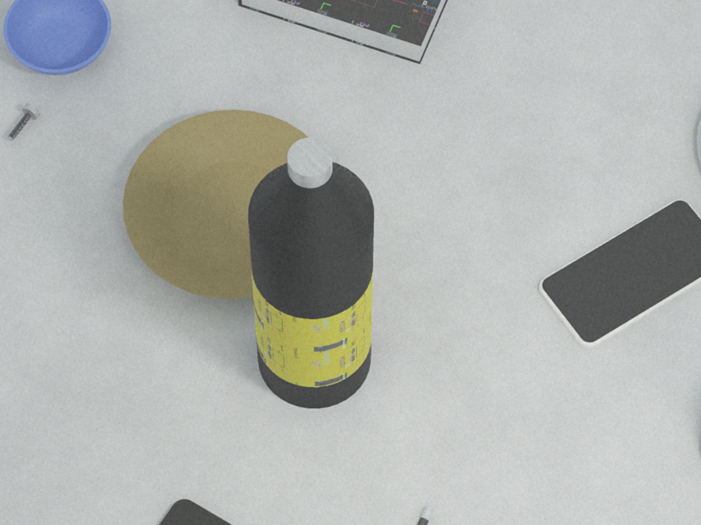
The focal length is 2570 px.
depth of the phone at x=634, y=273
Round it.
2m
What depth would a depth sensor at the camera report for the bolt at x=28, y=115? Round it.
2.1m
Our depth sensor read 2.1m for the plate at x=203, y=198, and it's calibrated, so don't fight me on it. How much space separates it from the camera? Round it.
2.1m
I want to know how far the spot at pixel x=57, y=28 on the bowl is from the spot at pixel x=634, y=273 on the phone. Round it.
0.5m
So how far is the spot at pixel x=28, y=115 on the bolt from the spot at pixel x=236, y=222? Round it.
0.2m
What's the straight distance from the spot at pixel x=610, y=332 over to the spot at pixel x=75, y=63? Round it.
0.5m
